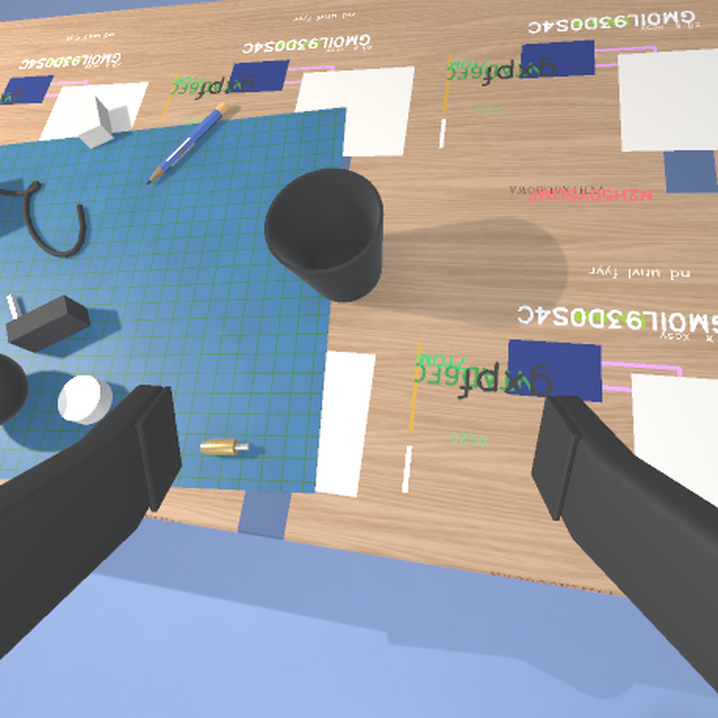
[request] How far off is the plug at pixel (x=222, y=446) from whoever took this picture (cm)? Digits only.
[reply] 38.2
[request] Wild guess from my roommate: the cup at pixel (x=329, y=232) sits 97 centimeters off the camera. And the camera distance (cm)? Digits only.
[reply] 41.7
